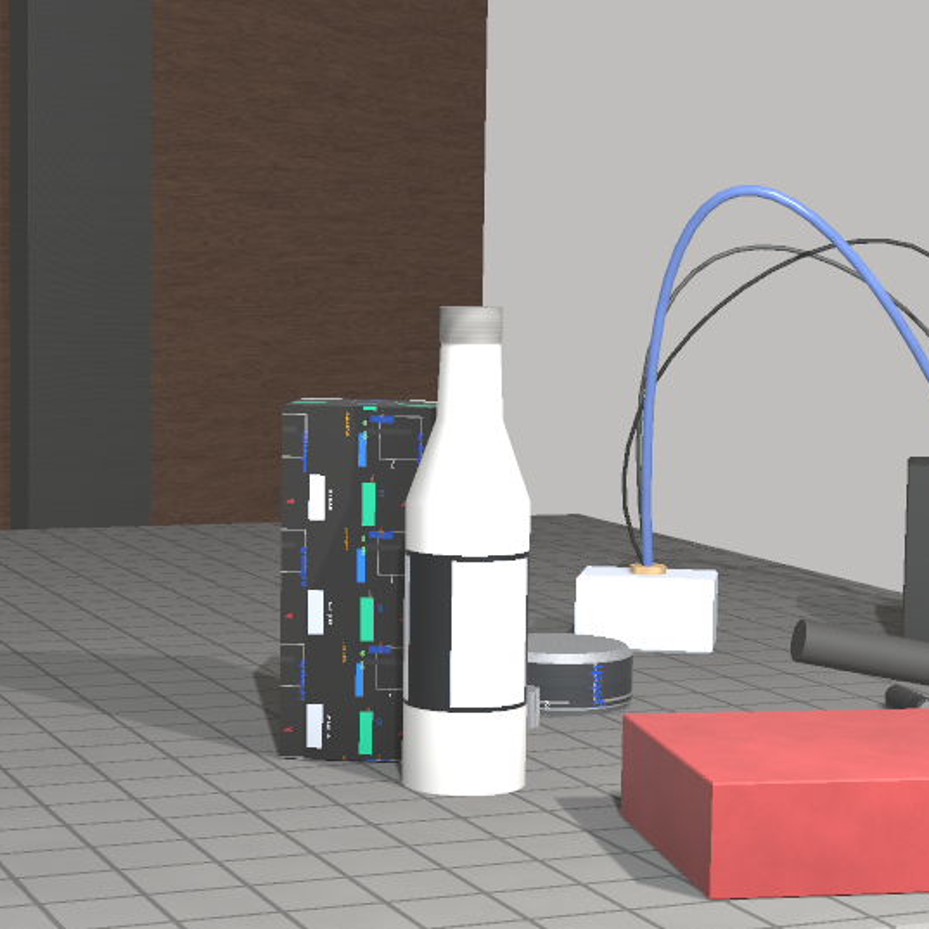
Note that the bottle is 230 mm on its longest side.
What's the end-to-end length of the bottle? 230 mm.
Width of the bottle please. 58 mm.
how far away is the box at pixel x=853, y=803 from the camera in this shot 1035 mm.
